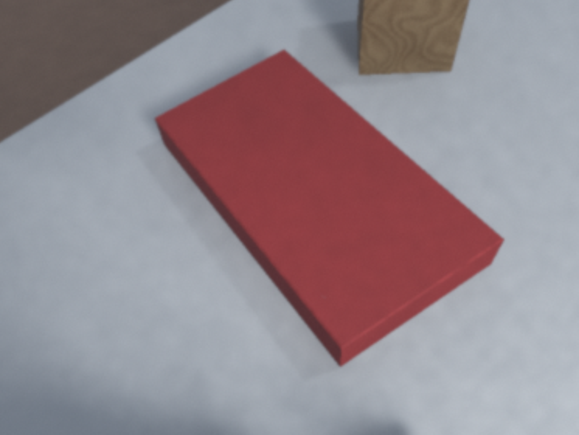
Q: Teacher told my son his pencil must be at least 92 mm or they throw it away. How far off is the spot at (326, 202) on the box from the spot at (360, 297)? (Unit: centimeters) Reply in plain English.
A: roughly 4.6 centimeters
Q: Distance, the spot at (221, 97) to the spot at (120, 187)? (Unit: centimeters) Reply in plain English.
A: approx 6.8 centimeters
